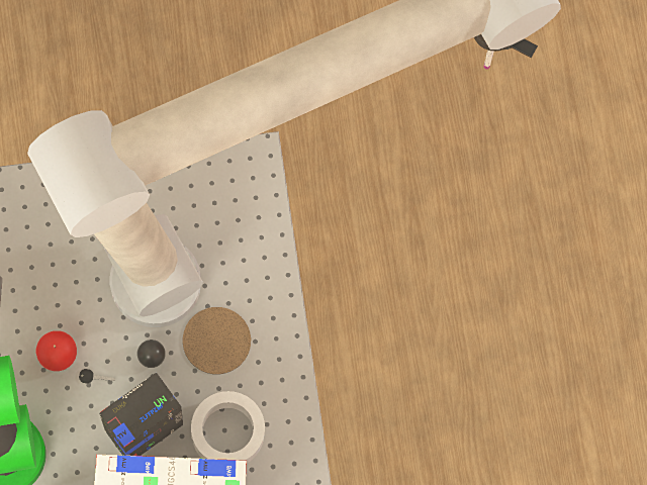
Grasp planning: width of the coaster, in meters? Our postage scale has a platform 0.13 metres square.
roughly 0.1 metres
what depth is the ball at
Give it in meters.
I'd say 2.98 metres.
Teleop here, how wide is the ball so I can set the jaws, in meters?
Approximately 0.04 metres.
